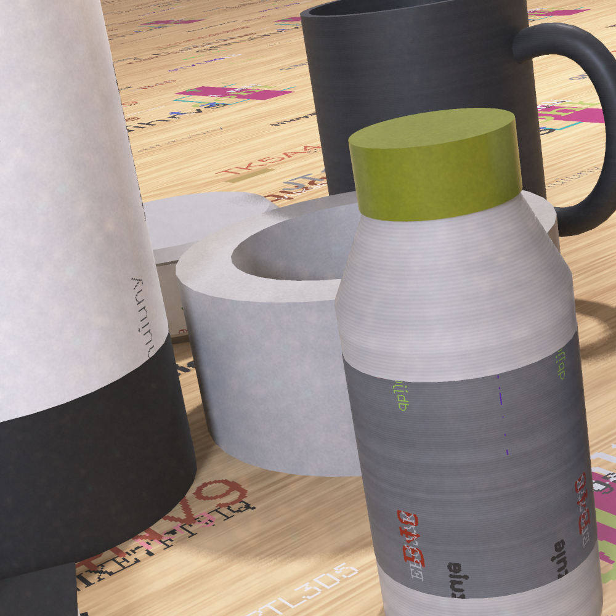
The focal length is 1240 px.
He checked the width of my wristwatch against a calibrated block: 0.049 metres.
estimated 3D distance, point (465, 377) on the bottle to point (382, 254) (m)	0.026
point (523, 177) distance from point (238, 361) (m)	0.138
